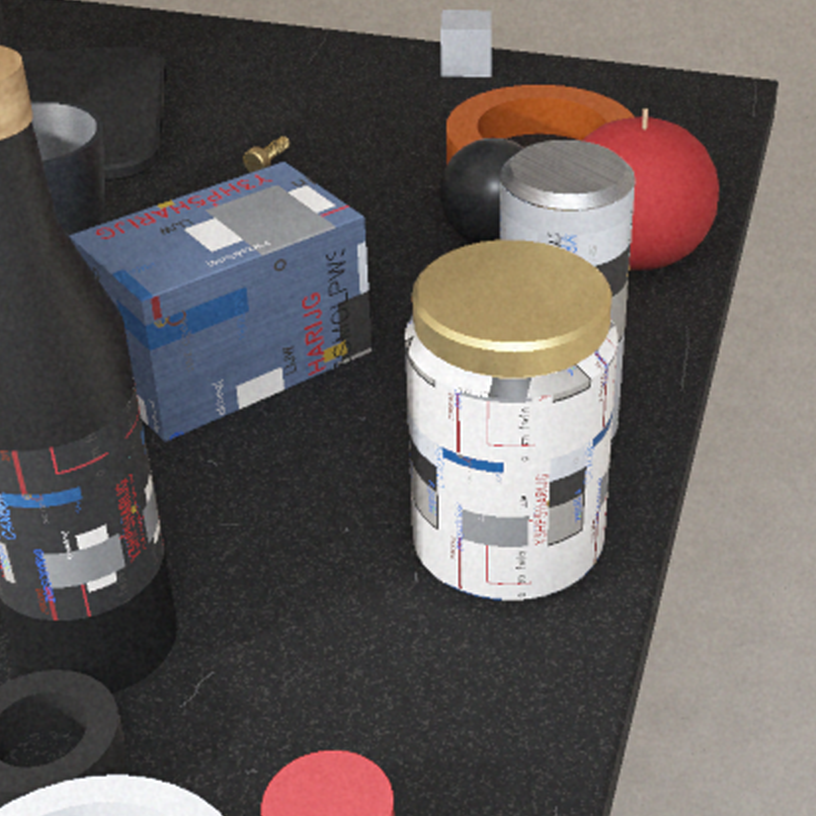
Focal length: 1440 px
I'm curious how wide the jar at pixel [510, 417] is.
2.9 in
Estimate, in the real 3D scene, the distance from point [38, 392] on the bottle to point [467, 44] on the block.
21.7 in
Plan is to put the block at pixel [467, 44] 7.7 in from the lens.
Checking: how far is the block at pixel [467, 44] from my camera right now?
36.7 in
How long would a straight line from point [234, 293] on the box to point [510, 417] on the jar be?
7 in
